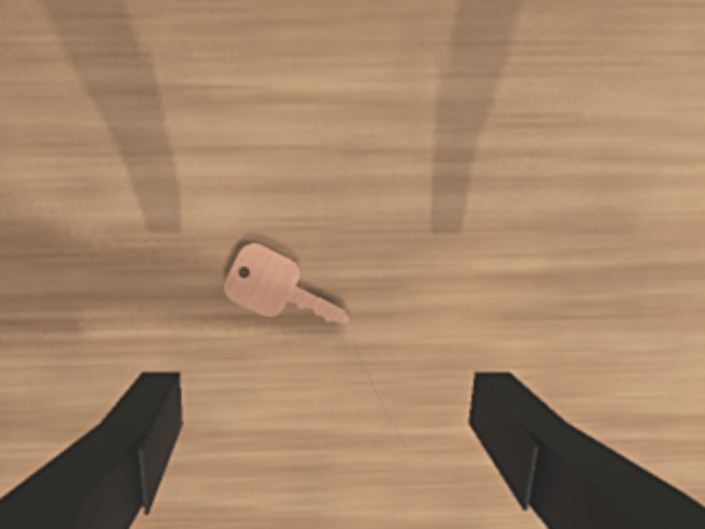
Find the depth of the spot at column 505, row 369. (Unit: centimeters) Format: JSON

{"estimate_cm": 17.7}

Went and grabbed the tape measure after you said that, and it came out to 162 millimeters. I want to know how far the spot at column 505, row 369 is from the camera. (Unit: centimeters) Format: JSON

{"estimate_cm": 16.2}

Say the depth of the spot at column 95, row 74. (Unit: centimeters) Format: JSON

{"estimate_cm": 12.3}

